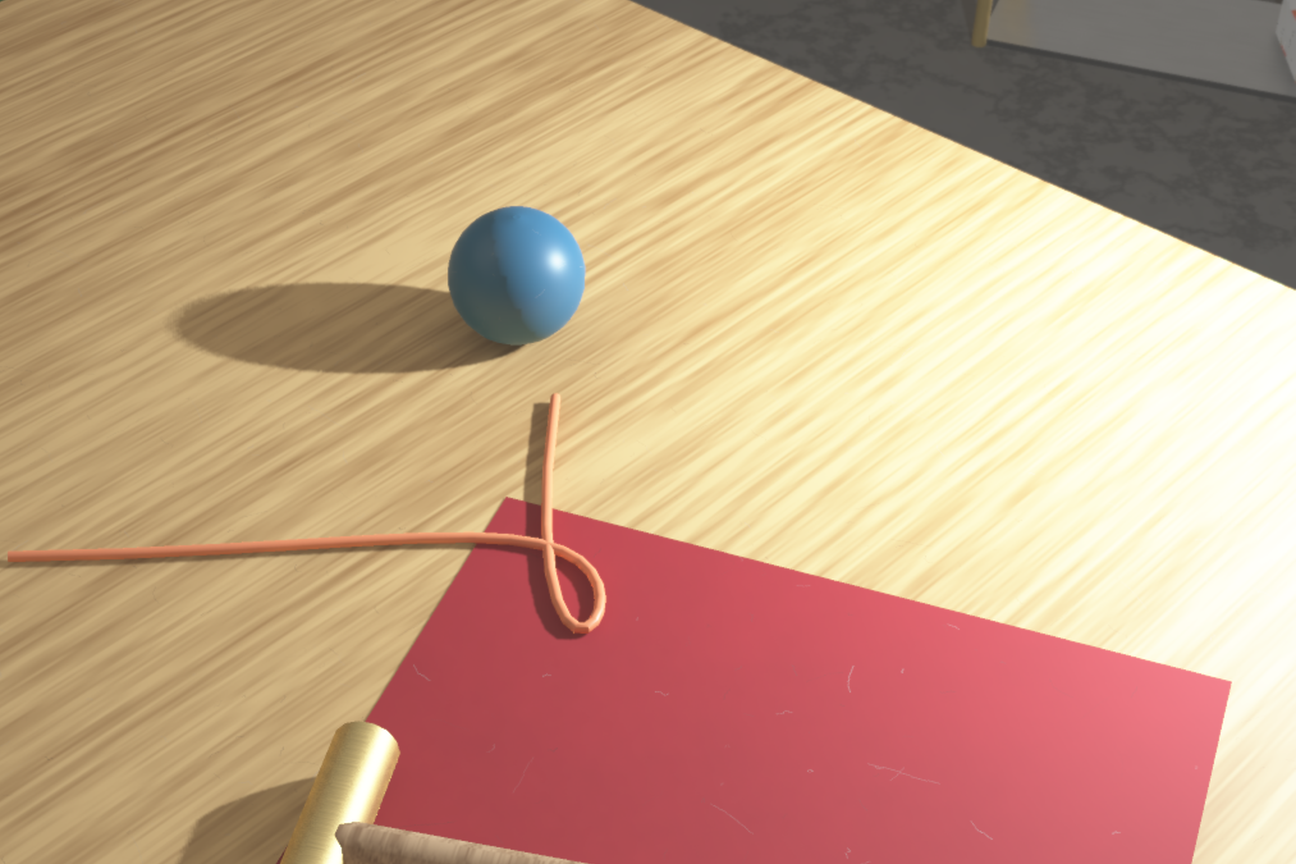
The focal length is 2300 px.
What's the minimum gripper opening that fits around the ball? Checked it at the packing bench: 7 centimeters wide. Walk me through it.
Real size = 7.0 cm (from the question)
Answer: 7.0 cm
